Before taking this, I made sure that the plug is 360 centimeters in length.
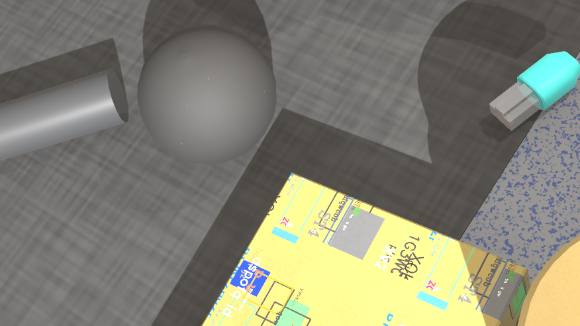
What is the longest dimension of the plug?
I think there's been a mix-up: it looks like 3.7 centimeters, not 360 centimeters.
